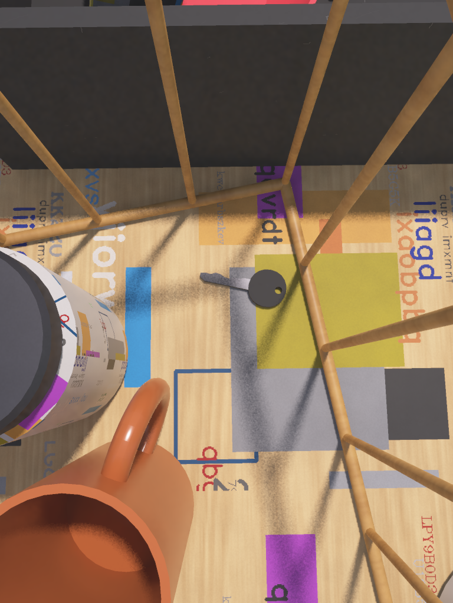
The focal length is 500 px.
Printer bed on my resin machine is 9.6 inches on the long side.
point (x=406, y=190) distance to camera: 11.5 inches
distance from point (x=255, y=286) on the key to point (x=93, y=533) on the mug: 6.1 inches
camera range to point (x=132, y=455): 7 inches
